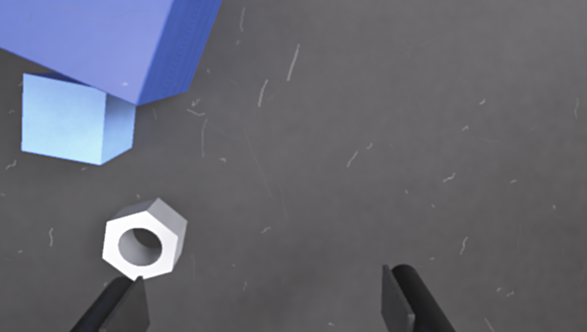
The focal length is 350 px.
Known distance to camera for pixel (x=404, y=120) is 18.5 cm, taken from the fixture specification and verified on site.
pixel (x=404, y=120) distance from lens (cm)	18.5
